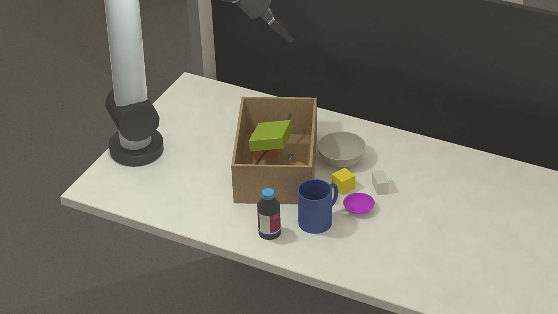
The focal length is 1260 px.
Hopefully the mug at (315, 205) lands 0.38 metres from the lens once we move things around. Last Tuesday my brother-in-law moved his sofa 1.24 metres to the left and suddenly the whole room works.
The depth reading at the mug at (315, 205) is 3.03 metres.
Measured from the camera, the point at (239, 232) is 3.09 metres away.
